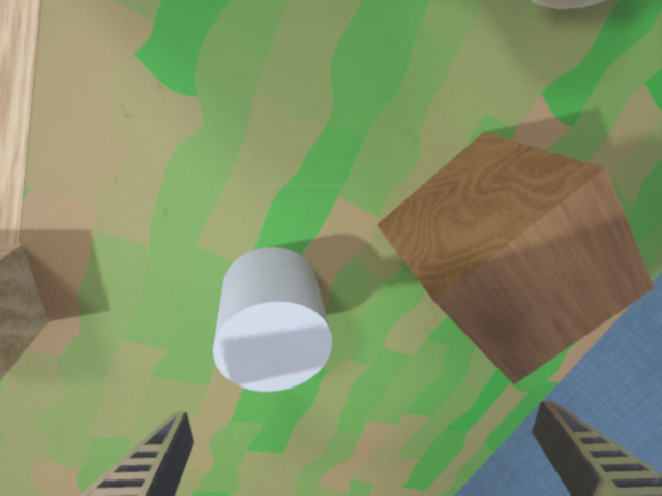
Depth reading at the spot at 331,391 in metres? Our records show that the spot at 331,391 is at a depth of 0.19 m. 0.19
